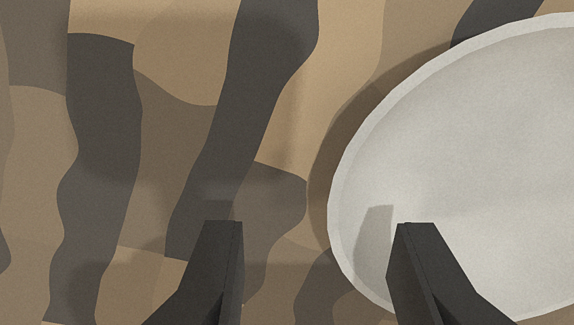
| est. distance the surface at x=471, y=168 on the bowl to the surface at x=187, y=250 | 0.095 m |
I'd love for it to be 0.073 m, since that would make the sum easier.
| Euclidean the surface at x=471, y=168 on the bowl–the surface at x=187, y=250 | 0.095 m |
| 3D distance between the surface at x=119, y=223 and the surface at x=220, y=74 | 0.062 m |
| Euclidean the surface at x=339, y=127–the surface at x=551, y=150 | 0.061 m |
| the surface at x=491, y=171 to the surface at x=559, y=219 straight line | 0.032 m |
